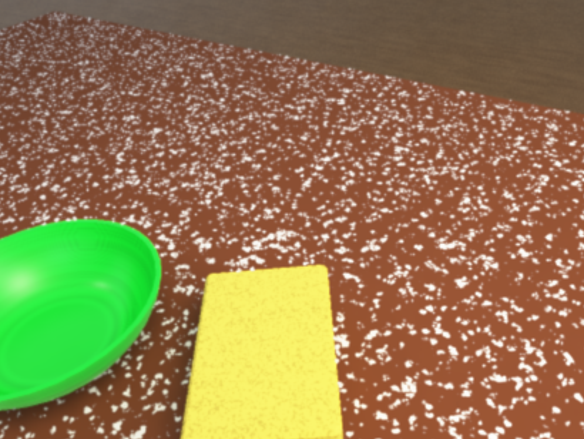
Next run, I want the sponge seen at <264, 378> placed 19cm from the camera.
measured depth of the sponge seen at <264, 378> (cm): 27.8
